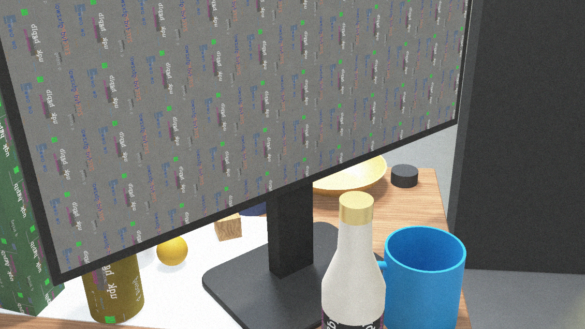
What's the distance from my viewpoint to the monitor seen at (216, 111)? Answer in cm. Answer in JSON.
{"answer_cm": 58.4}
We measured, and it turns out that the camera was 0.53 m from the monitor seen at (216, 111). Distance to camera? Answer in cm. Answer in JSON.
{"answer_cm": 53}
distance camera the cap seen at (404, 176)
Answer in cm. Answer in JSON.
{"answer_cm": 87.7}
